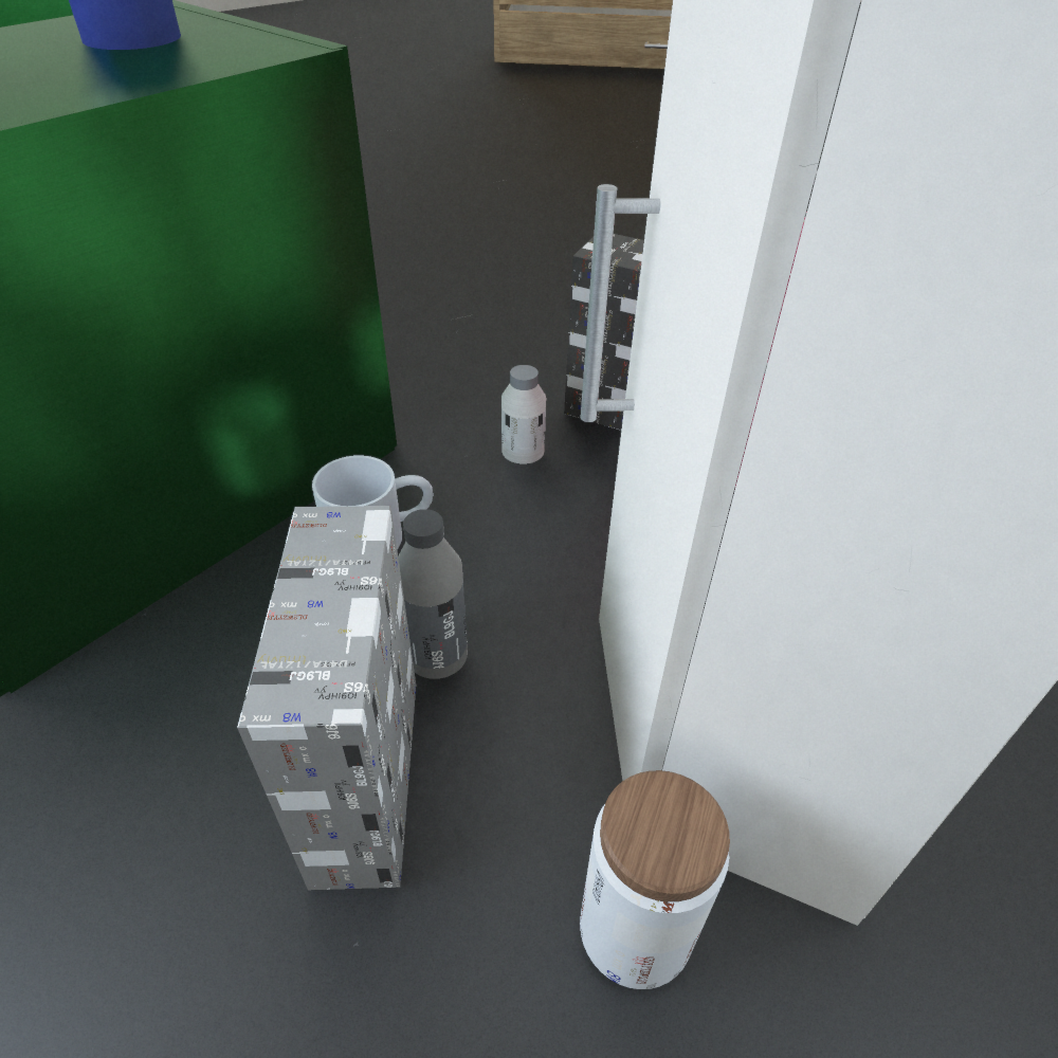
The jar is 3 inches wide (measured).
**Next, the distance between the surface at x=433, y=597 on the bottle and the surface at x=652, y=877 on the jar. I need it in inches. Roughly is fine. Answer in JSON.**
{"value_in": 11}

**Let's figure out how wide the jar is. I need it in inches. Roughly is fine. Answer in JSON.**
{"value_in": 3}

